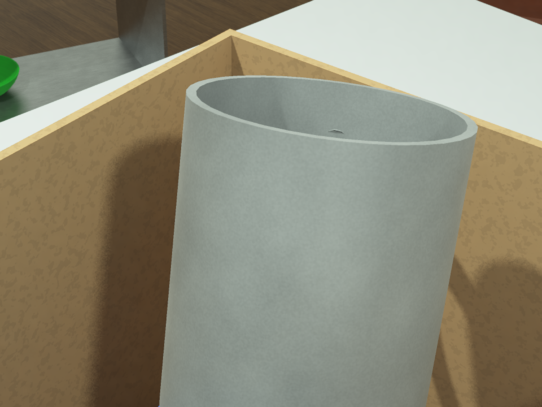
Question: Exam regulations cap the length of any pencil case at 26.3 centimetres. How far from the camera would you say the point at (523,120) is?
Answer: Around 78.2 centimetres

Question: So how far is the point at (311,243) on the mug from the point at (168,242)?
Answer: Around 19 centimetres

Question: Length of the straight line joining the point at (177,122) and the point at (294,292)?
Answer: Around 16.6 centimetres

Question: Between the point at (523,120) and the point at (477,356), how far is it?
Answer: Around 41.8 centimetres

